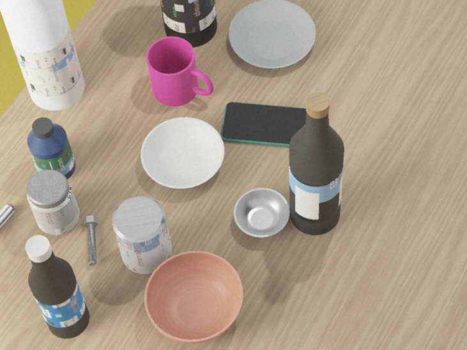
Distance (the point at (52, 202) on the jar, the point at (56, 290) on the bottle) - 0.6 ft
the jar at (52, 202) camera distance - 5.3 ft
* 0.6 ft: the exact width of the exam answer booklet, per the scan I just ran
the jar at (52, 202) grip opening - 0.2 ft
